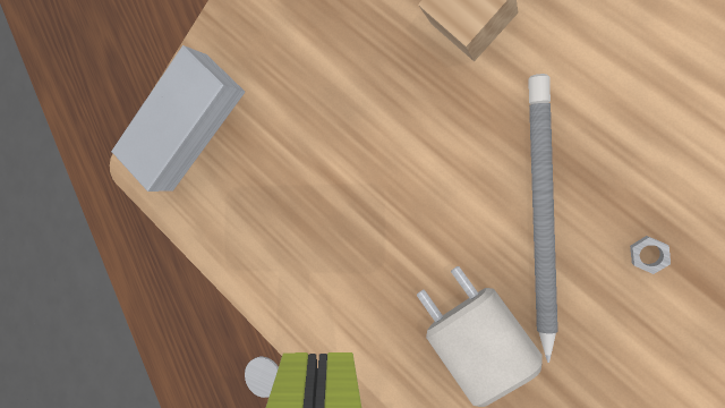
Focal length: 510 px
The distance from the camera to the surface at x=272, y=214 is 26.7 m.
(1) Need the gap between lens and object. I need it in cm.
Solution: 26.7 m can't be right. It looks like about 26.7 cm.
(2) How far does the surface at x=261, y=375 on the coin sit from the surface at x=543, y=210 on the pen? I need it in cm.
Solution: I'd say 16.5 cm.
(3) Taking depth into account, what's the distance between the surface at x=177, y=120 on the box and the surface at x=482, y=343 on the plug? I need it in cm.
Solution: It comes to 17.9 cm.
